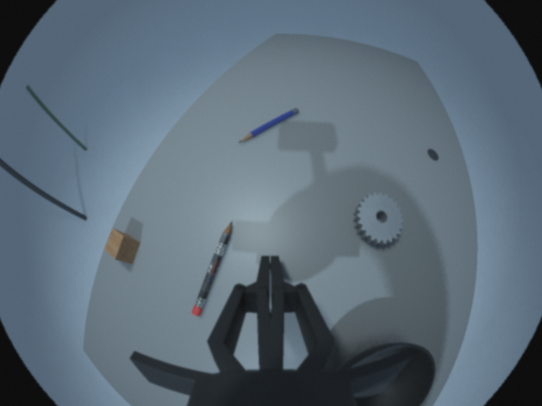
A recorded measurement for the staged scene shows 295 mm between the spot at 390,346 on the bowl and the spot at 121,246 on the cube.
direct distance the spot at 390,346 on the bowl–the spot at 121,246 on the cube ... 295 mm
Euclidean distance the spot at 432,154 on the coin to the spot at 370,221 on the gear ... 186 mm
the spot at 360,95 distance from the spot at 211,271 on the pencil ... 367 mm
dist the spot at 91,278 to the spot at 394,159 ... 1722 mm
